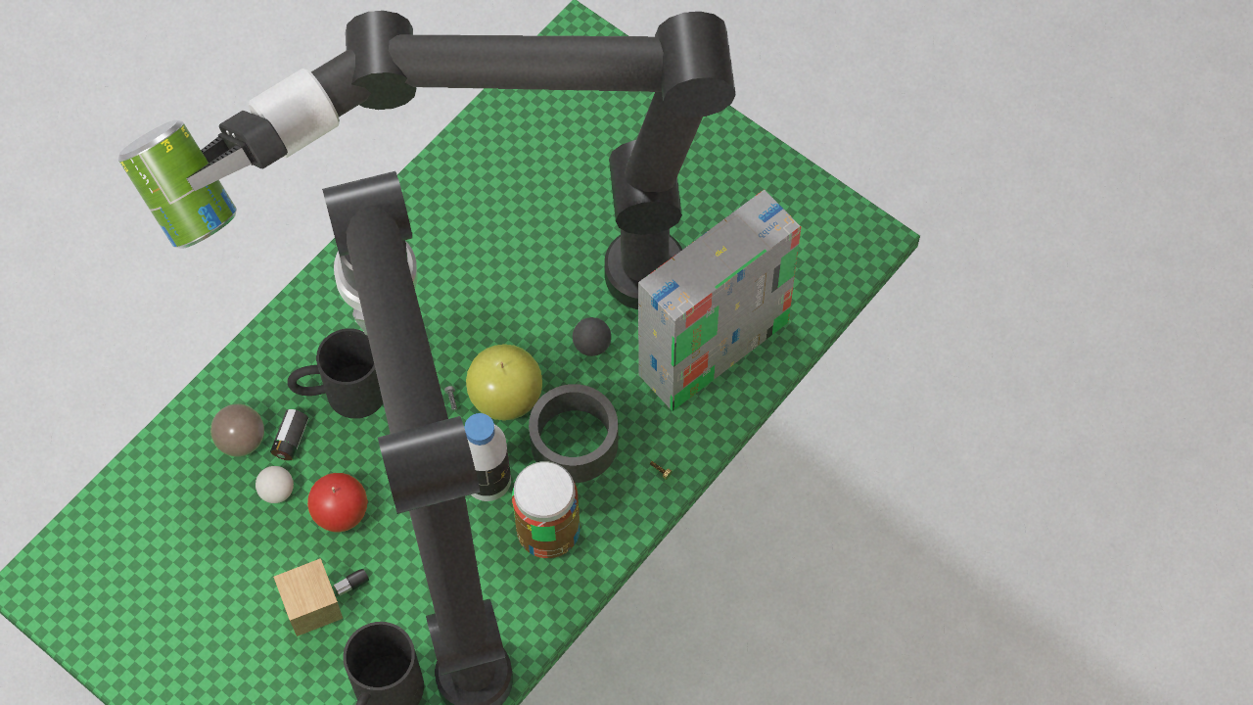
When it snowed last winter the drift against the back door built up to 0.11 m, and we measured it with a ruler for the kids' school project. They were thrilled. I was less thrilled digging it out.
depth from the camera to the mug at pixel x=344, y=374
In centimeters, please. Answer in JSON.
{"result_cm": 242}

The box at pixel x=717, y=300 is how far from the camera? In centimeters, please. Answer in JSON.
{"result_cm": 224}

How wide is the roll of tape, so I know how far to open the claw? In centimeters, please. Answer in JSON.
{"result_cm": 9}

